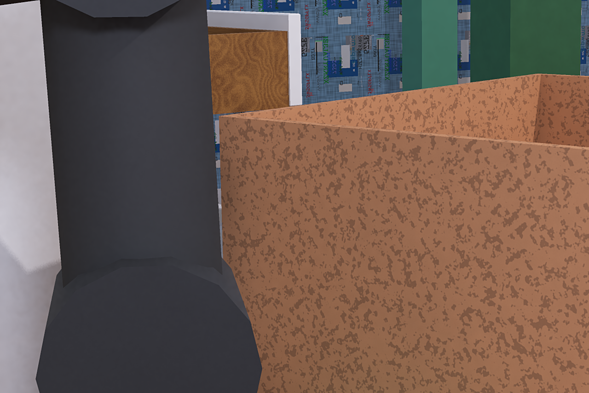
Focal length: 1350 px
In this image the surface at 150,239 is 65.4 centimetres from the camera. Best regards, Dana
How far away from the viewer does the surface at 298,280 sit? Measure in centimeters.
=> 90.4 centimetres
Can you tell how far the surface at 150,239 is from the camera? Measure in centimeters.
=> 65.4 centimetres
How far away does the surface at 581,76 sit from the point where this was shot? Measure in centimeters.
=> 118.7 centimetres
